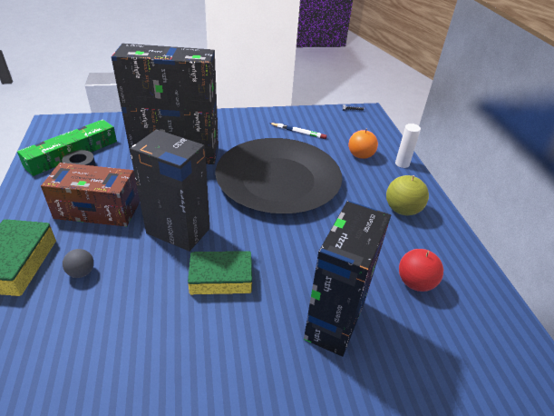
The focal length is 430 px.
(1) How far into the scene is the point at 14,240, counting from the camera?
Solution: 25.5 inches
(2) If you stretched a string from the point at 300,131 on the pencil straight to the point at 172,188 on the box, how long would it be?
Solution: 17.6 inches
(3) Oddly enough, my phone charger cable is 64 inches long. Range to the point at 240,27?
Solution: 94.9 inches
